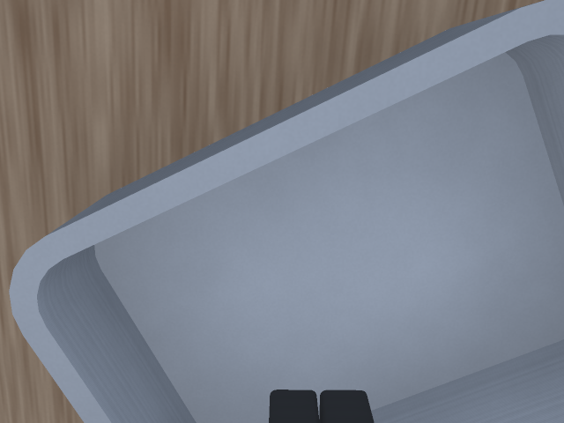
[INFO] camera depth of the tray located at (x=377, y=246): 13.1 centimetres.
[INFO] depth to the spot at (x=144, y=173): 12.8 centimetres.
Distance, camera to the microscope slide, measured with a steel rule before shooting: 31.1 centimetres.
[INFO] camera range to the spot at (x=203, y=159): 9.2 centimetres.
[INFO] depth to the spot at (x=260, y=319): 13.7 centimetres.
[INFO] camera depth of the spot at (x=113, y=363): 11.9 centimetres.
